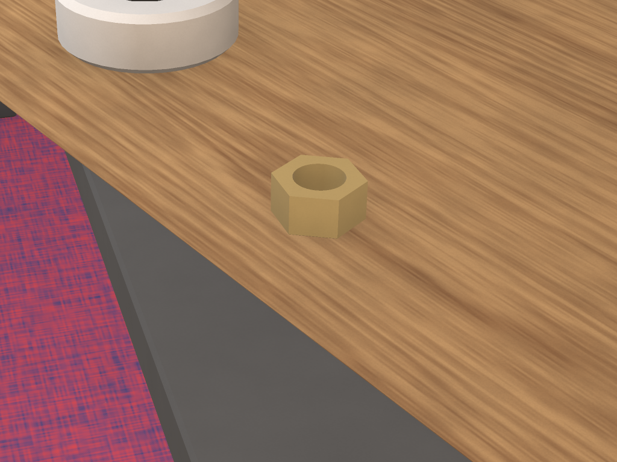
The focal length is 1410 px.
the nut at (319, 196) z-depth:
627 mm
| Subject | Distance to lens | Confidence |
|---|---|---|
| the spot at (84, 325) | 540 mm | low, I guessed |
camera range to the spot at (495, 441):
520 mm
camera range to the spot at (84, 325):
1774 mm
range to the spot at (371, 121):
733 mm
